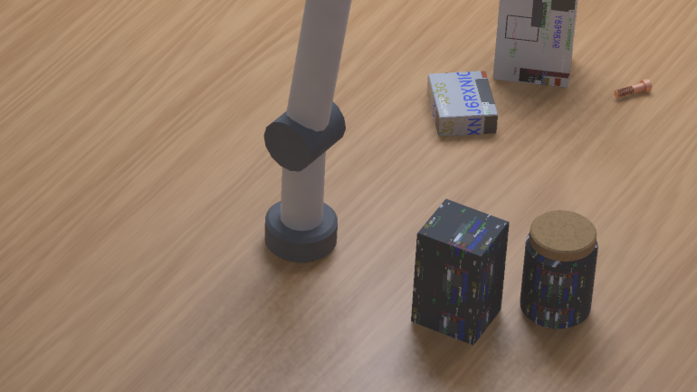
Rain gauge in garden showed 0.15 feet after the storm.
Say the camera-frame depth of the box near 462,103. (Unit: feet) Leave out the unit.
11.6
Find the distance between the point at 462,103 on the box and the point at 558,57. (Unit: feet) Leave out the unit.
0.5
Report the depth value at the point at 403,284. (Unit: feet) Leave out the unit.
11
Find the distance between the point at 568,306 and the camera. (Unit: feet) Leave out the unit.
10.7
